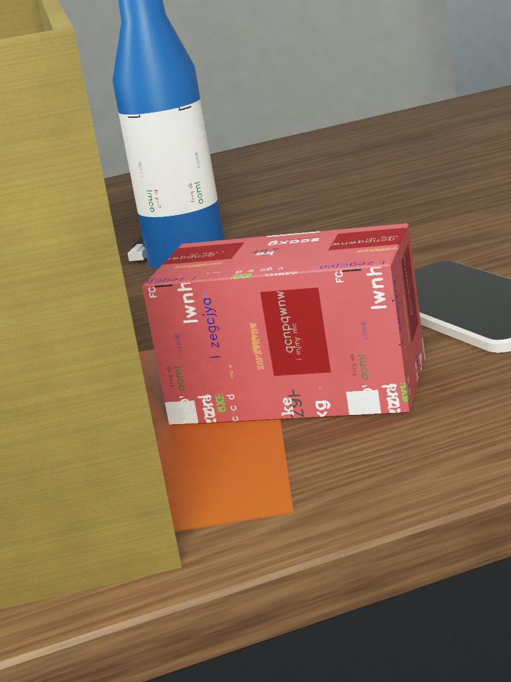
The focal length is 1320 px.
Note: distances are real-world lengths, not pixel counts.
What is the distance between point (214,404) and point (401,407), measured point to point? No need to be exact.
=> The distance is about 10 centimetres.
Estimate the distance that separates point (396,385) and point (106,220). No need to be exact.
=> ~21 centimetres
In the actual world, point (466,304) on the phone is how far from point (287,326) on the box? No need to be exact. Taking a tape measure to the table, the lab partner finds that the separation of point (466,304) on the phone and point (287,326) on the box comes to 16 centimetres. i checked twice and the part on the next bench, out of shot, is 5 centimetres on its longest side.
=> It comes to 16 centimetres.
